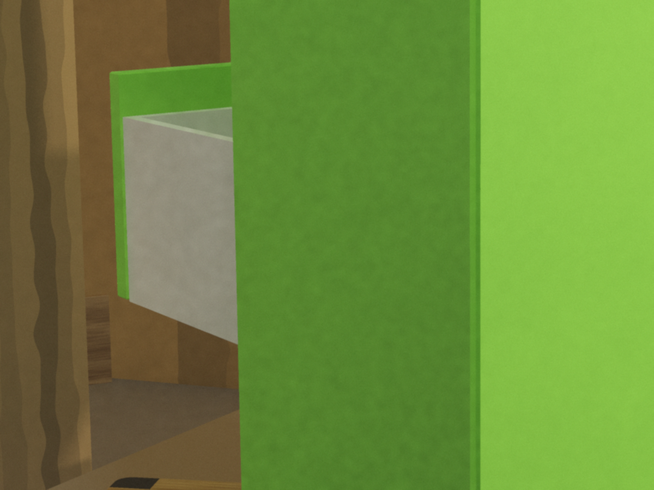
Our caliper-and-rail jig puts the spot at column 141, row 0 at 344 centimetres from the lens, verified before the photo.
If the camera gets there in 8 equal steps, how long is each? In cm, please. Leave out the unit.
43
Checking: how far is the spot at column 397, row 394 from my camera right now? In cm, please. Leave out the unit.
73.2
